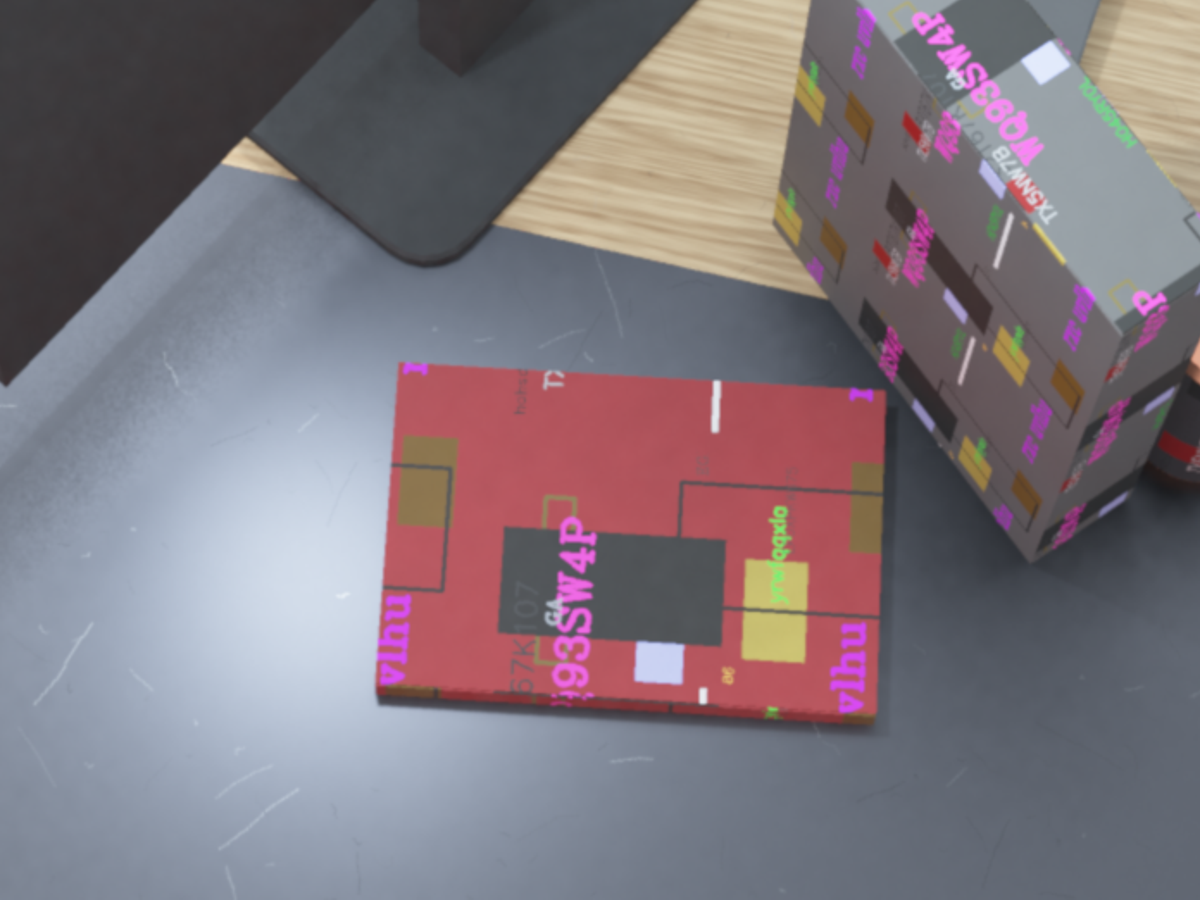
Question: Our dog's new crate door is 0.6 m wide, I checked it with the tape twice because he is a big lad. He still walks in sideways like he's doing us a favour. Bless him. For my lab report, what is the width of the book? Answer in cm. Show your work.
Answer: Distance from the camera ≈ 186.6 cm
Edges: (624, 709), (644, 379)
Size in the image = √((644 − 624)² + (709 − 379)²) = 331 px
Focal length ≈ 4330 px
Physical size = distance from the camera × size in the image / focal length = 186.6 × 331 / 4330 = 14.3 cm
